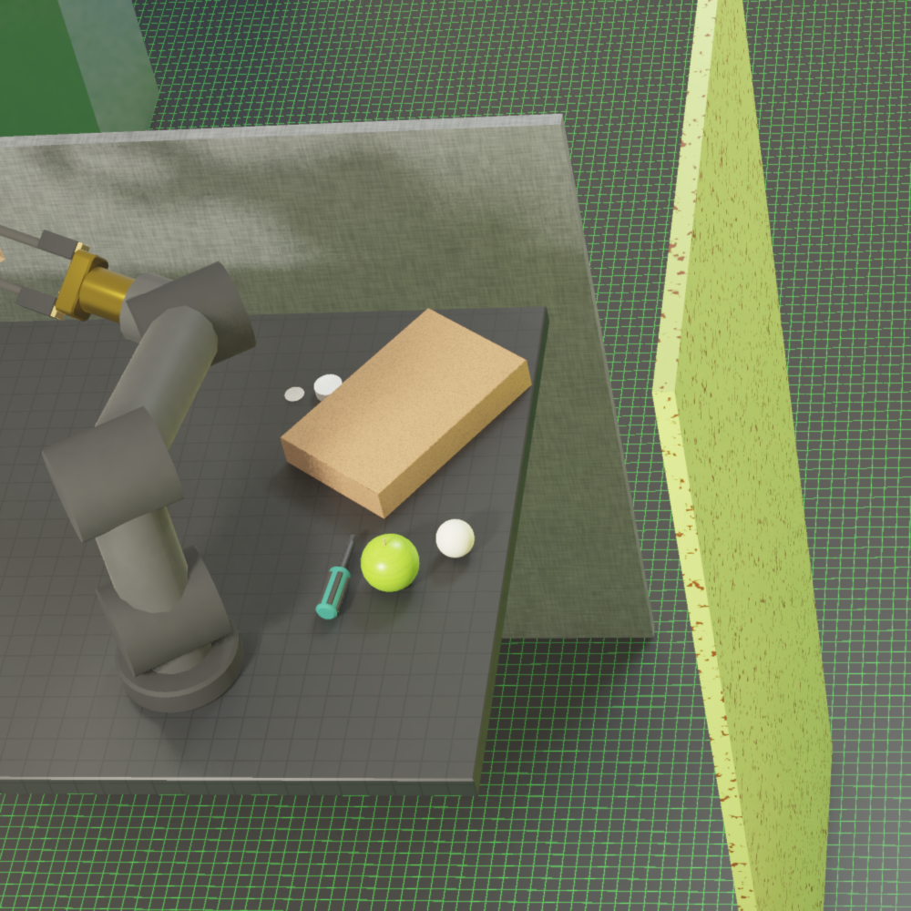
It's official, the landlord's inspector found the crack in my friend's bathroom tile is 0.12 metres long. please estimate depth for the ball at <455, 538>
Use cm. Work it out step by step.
Physical size ≈ 4.2 cm
Edges: (436, 538), (474, 538)
Size in pixels = 474 - 436 = 38 px
Focal length ≈ 3060 px
Depth = focal length × physical size / size in pixels = 3060 × 4.2 / 38 = 338.2 cm
